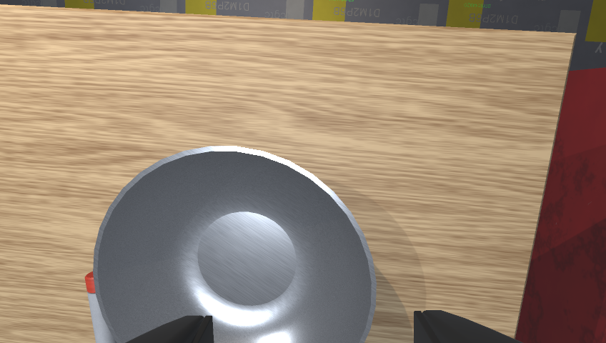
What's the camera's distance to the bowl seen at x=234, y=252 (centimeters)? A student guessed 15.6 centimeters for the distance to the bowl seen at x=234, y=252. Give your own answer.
approximately 27.7 cm
